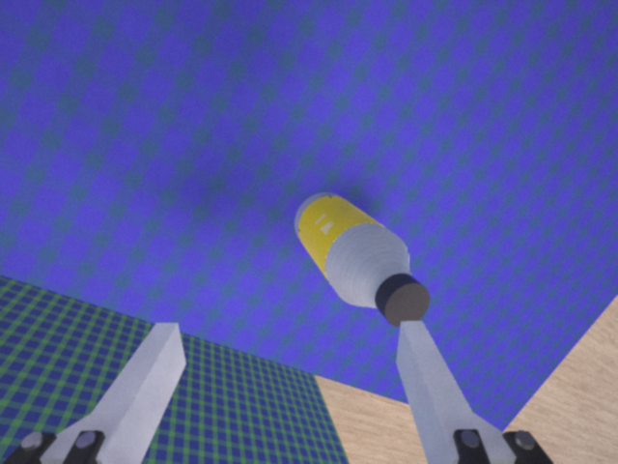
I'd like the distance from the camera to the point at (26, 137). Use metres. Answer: 0.245 metres
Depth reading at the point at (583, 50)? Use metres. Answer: 0.353 metres
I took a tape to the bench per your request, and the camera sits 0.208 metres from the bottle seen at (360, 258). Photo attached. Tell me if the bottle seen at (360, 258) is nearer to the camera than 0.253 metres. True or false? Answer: true
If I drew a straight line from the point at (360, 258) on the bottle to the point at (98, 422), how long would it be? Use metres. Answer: 0.15 metres
